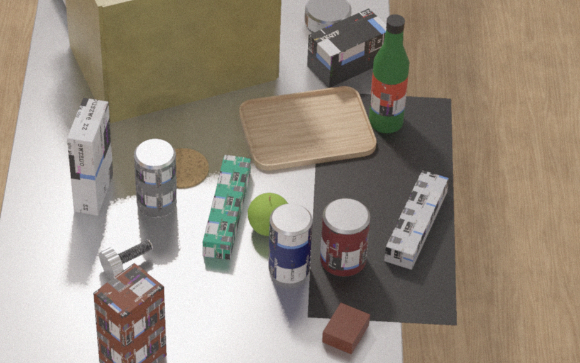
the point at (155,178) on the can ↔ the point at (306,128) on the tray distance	0.34 meters
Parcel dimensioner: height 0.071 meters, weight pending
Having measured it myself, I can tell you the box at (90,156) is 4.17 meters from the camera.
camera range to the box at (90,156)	4.17 meters
